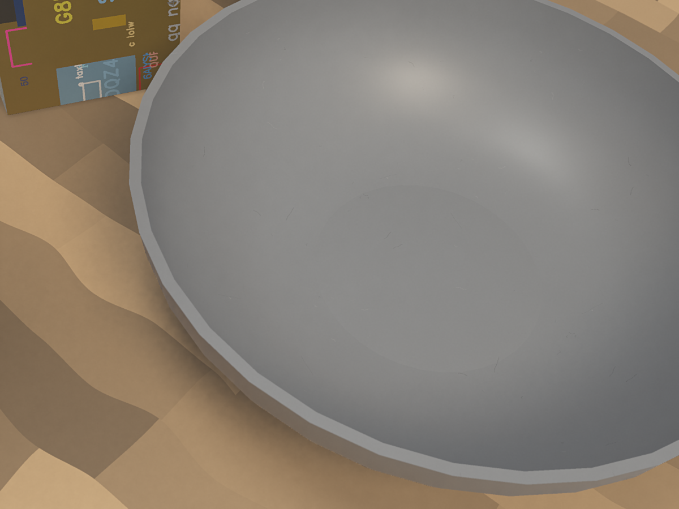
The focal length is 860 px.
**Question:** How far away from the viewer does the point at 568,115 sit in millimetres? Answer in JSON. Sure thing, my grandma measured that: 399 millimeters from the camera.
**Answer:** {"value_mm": 399}

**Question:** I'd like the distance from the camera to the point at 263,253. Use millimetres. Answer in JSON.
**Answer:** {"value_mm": 351}

